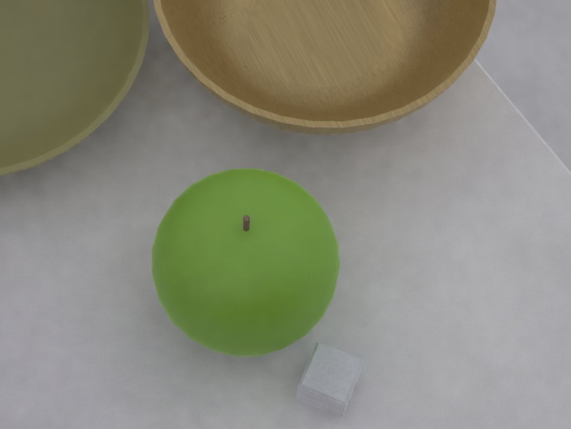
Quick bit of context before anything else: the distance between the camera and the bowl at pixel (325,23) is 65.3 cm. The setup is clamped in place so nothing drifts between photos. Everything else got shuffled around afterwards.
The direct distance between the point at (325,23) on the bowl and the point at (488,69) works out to 51.8 cm.
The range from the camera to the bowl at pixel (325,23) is 65.3 cm.
